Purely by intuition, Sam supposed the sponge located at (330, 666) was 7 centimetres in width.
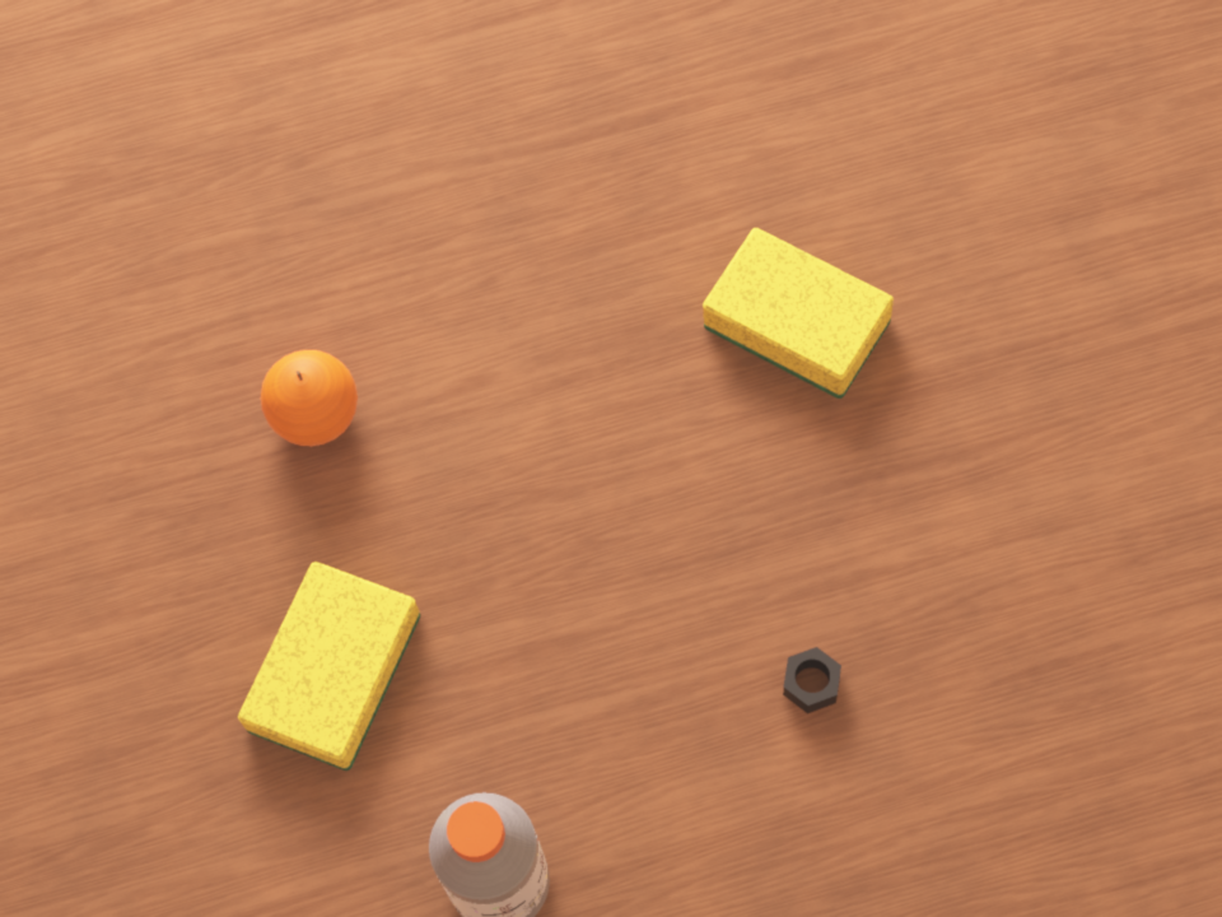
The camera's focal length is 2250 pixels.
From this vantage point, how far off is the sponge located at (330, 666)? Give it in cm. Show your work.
Actual span ≈ 7.4 cm
Edge pixels: (275, 640), (386, 691)
Apparent span = sqrt((386 - 275)^2 + (691 - 640)^2) = 122 px
Distance = focal length * actual span / apparent span = 2250 * 7.4 / 122 = 136.5 cm
